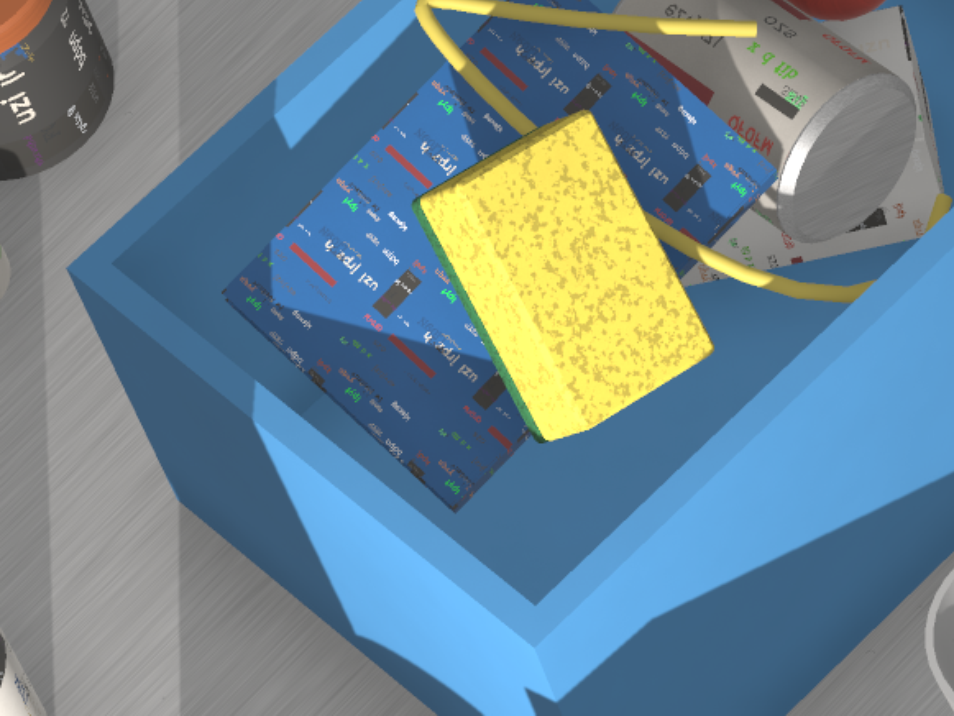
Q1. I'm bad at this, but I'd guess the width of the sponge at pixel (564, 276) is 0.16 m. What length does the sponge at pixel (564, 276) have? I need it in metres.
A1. 0.11

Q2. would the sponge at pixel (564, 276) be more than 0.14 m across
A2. No

